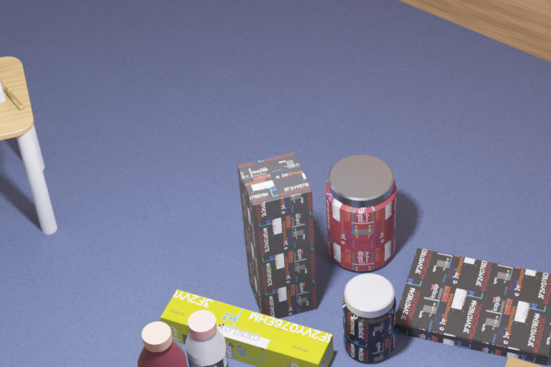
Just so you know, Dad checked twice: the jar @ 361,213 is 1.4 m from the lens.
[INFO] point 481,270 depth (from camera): 1.4 m.
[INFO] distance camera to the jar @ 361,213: 1.4 m.
